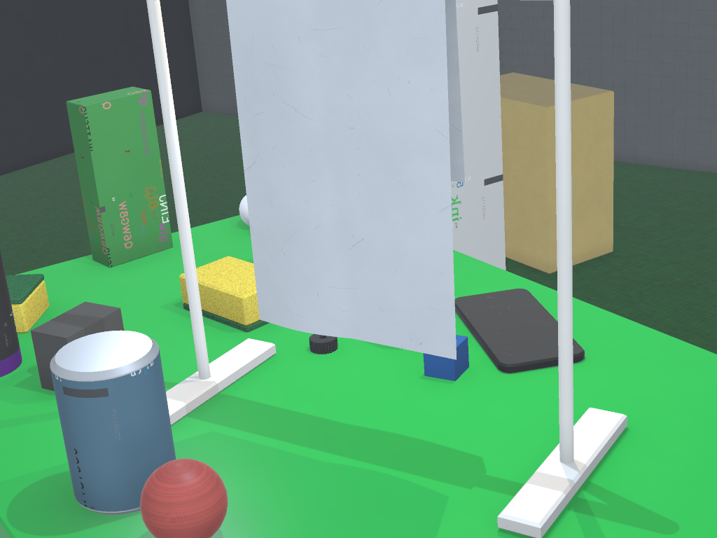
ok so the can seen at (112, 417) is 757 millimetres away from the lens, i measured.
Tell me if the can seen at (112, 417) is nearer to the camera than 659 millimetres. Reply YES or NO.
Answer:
NO
